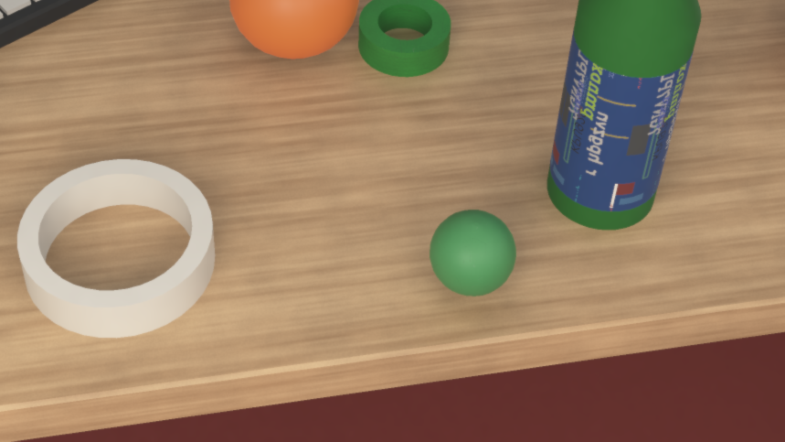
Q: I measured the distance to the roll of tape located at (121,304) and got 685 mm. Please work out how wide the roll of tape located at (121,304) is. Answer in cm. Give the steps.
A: Depth: about 68.5 cm (your figure)
Endpoints: (23, 270), (212, 226)
Span in the image = sqrt((212 - 23)^2 + (270 - 226)^2) = 194 px
Focal length: about 1390 px
Physical span = depth * span in the image / focal length = 68.5 * 194 / 1390 = 9.6 cm
